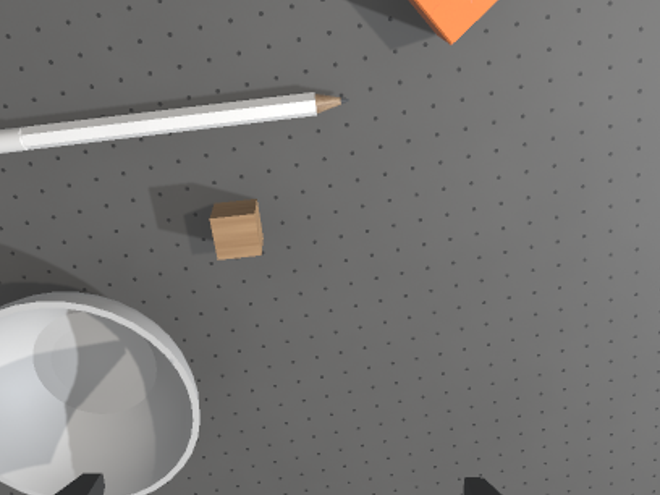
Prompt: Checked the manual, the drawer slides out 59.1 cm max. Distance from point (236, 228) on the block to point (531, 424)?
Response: 19.2 cm

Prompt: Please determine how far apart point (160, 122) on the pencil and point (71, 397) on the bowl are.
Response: 14.9 cm

